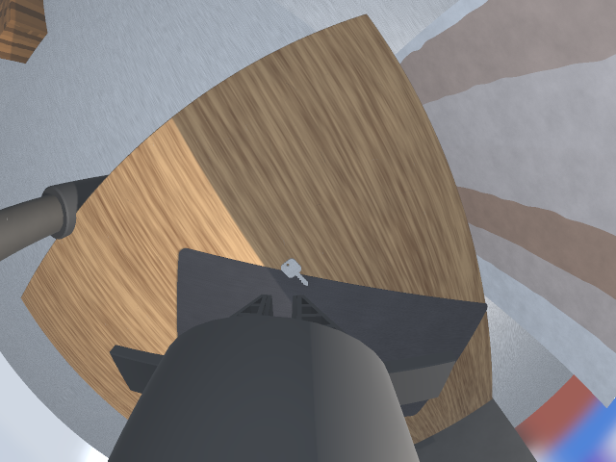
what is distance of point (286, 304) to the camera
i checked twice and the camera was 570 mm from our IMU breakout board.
~349 mm
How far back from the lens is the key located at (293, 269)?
~331 mm
